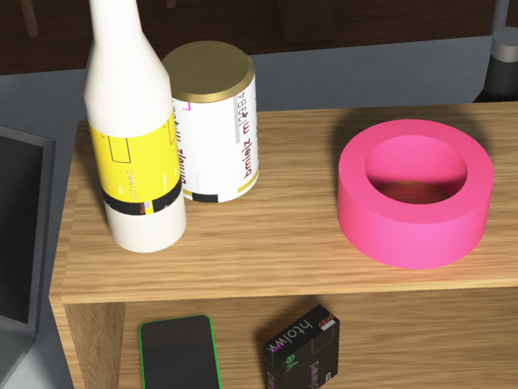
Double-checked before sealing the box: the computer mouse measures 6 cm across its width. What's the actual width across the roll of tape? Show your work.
Distance from the camera ≈ 71.8 cm
Endpoints: (338, 190), (490, 197)
Apparent size = √((490 - 338)² + (197 - 190)²) = 152 px
Focal length ≈ 980 px
Physical size = distance from the camera · apparent size / focal length = 71.8 · 152 / 980 = 11.1 cm
